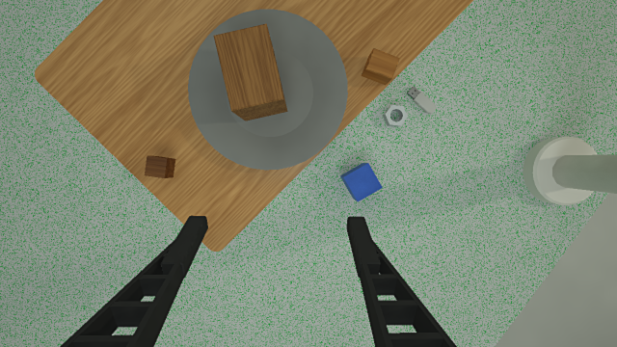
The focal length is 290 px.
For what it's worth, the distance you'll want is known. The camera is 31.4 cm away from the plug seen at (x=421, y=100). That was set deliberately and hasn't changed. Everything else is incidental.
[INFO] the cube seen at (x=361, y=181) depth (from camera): 29.4 cm
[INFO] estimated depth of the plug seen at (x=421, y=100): 31.4 cm
